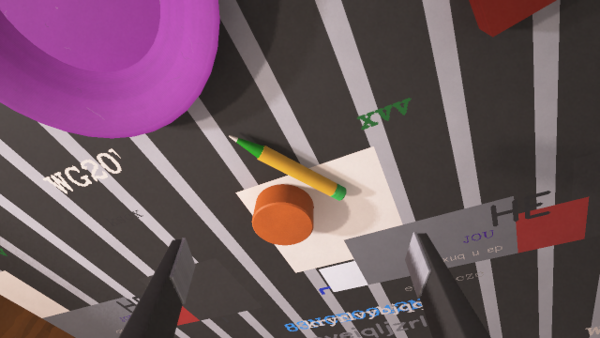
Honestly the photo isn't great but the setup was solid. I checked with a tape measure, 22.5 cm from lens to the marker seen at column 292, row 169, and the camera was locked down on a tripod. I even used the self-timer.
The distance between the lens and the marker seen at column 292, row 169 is 22.5 cm.
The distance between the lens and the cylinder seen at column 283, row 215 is 23.6 cm.
